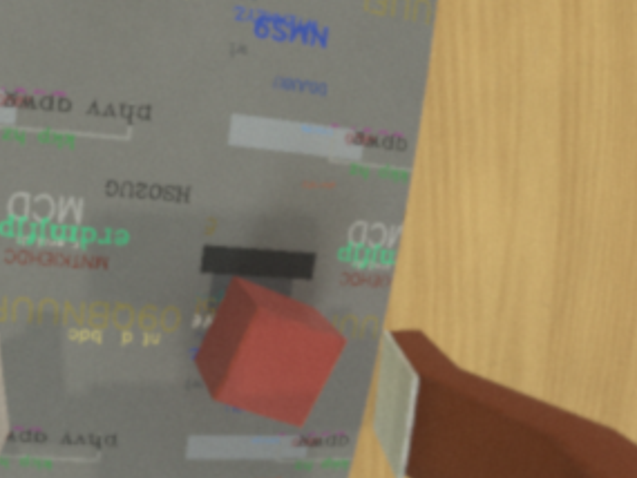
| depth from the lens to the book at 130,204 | 7.7 in. |
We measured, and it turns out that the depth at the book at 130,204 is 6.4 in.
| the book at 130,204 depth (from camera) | 6.4 in. |
